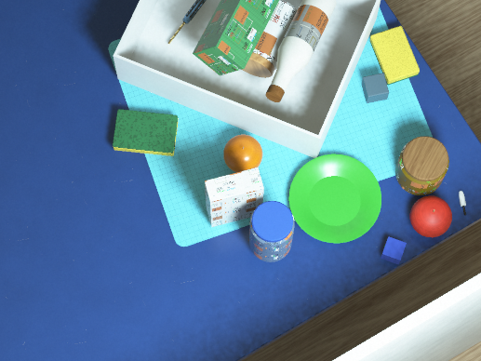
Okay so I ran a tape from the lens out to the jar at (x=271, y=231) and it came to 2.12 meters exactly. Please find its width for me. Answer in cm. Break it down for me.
Distance from the camera = 212.0 cm (given)
Endpoints: (249, 231), (293, 231)
Size in the image = 293 − 249 = 44 px
Focal length ≈ 1500 px
Real size = distance from the camera × size in the image / focal length = 212.0 × 44 / 1500 = 6.2 cm
